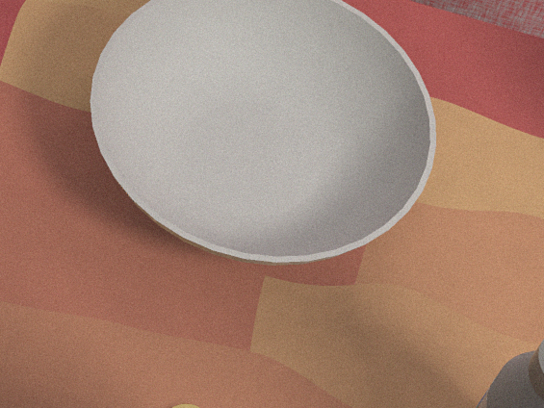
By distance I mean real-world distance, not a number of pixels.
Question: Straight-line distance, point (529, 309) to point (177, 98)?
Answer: About 0.201 meters apart.

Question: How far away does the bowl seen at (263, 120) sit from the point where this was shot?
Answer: Depth: 0.765 meters.

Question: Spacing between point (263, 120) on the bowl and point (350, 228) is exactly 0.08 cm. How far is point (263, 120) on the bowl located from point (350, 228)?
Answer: 0.08 cm can't be right. It looks like about 0.08 meters.

